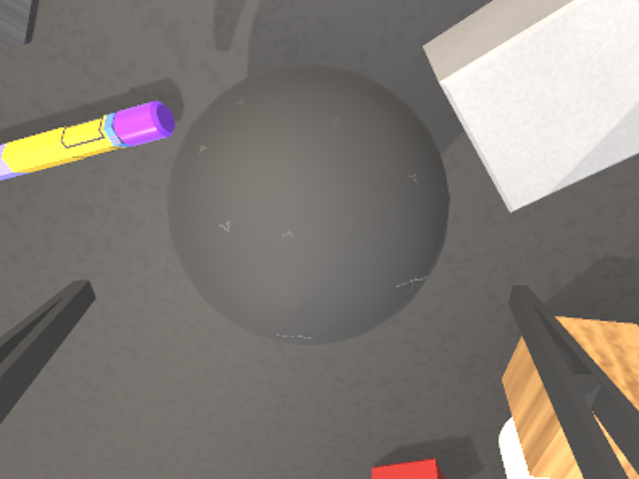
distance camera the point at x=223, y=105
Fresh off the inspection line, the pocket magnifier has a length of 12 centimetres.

7 centimetres.

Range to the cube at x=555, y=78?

6.4 centimetres.

